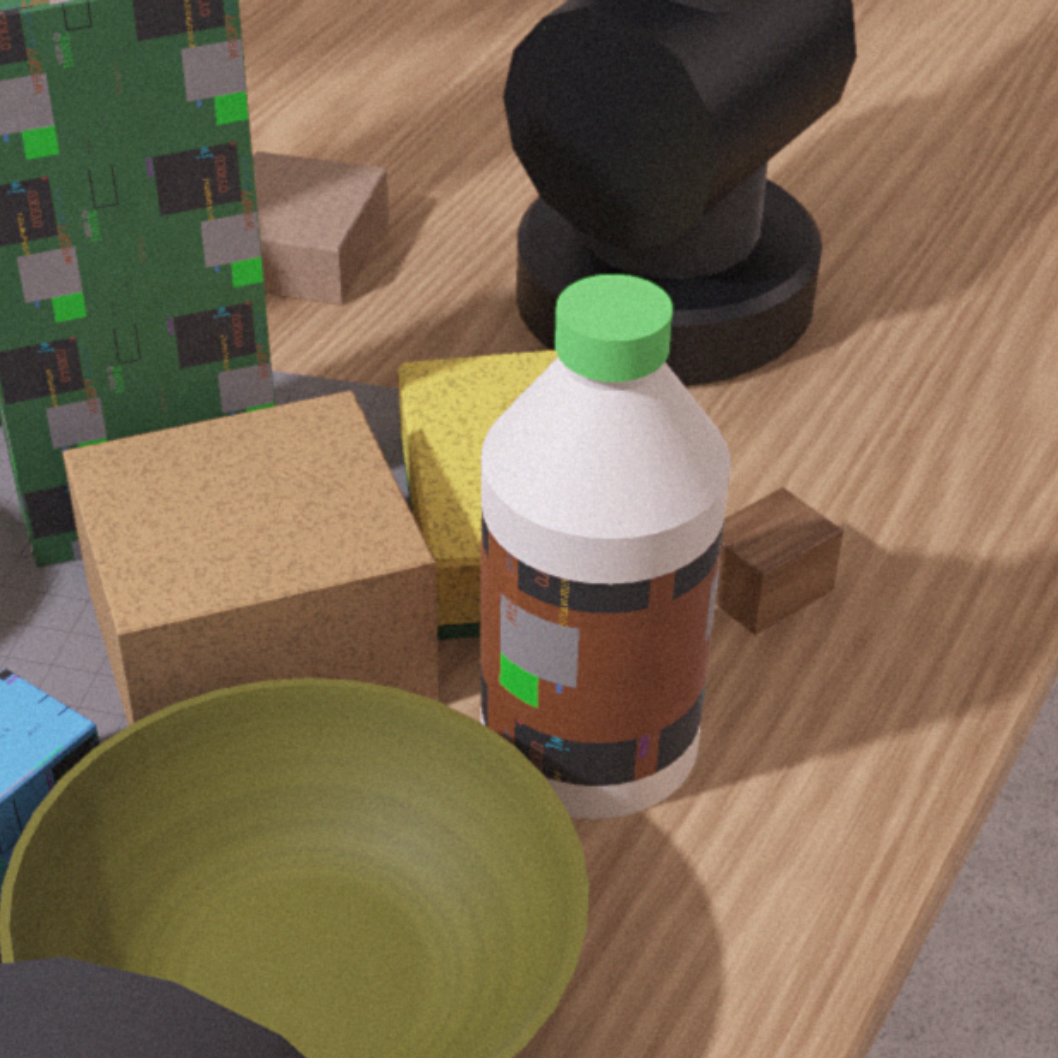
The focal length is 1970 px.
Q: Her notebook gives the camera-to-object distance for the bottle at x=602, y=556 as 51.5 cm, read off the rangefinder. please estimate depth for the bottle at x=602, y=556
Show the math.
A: Distance from the camera ≈ 51.5 cm (given)
So the depth is 51.5 cm.
